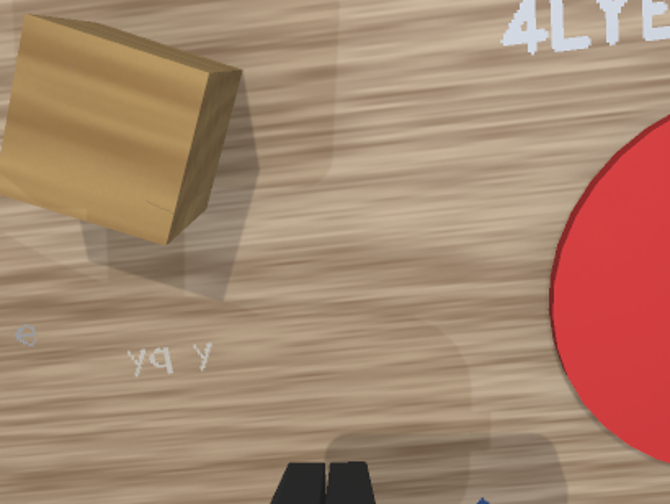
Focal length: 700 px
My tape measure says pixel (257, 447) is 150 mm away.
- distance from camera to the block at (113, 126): 105 mm
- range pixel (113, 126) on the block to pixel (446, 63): 60 mm
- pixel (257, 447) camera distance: 150 mm
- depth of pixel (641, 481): 147 mm
